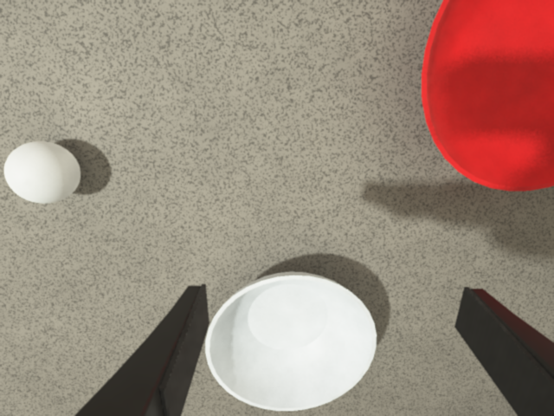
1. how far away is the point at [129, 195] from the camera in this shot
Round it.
Approximately 0.24m.
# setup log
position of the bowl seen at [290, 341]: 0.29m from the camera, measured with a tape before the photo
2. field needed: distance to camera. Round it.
0.29m.
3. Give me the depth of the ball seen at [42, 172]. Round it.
Approximately 0.19m.
